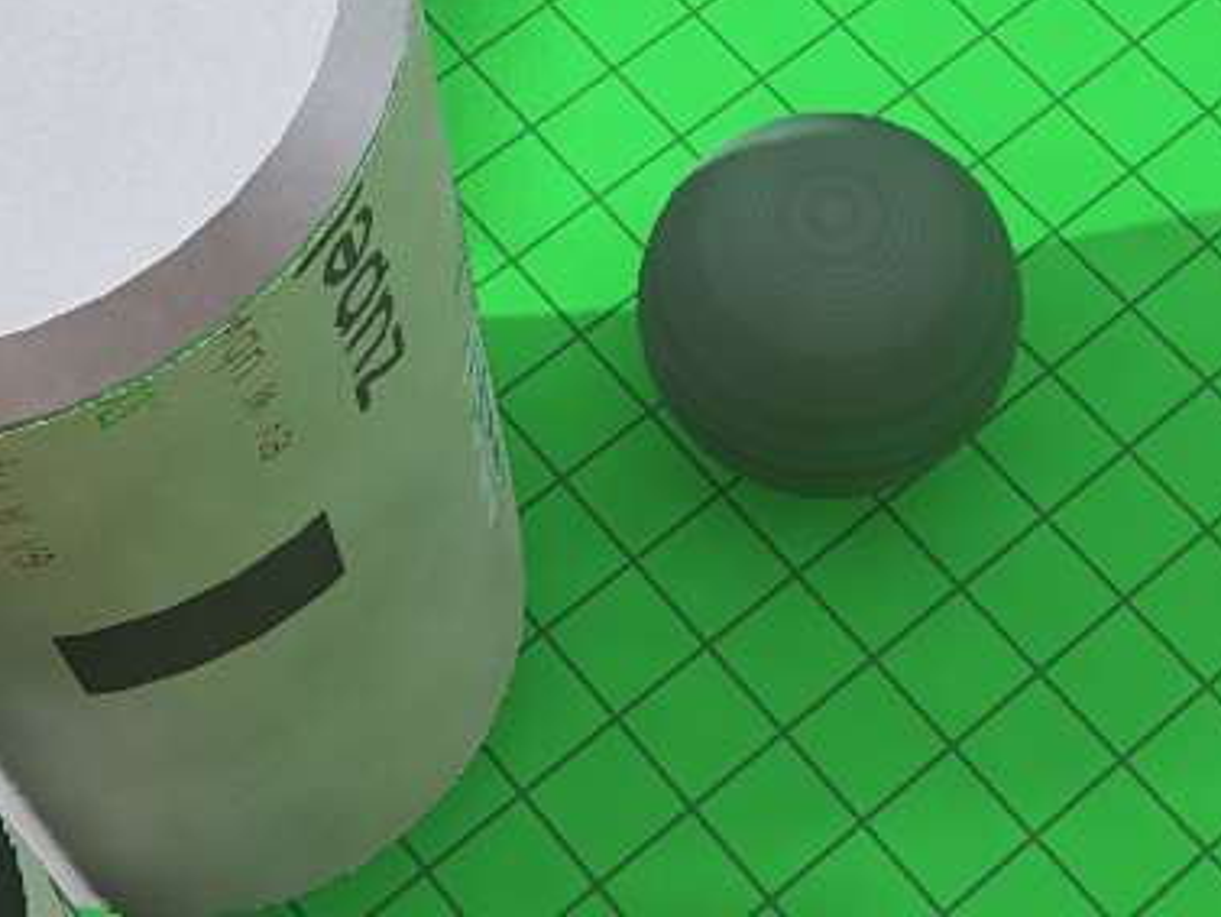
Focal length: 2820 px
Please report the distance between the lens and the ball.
about 27.1cm
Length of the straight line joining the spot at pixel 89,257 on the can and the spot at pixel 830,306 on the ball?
about 10.5cm
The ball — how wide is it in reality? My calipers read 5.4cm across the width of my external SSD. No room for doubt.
about 3.8cm
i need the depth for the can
about 17.9cm
